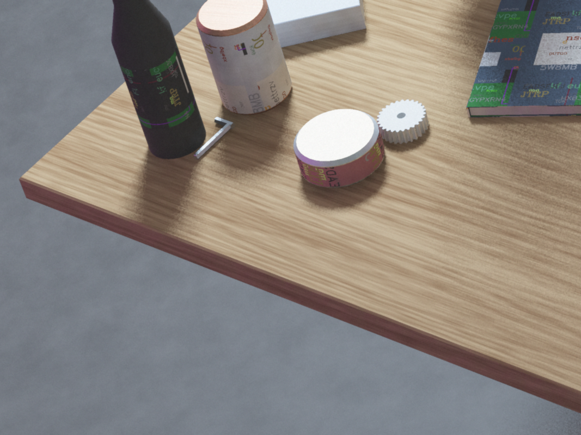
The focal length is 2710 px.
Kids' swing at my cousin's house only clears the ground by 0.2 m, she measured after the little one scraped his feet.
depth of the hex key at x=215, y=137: 2.72 m
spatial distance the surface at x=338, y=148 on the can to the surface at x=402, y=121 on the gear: 0.08 m
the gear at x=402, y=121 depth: 2.65 m
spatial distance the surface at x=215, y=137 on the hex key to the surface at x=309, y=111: 0.1 m
